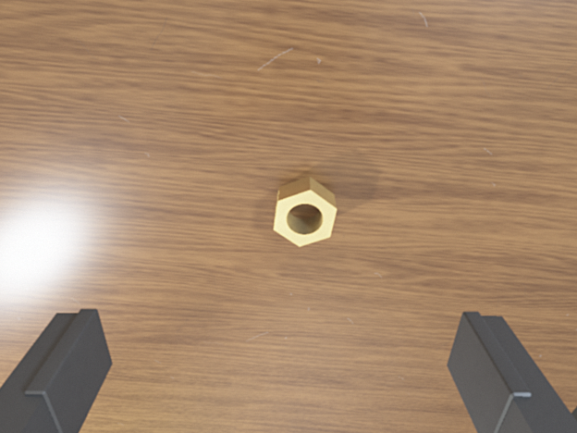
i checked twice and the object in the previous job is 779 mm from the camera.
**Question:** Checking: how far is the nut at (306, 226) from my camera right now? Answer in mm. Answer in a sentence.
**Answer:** It's roughly 225 mm from the lens.

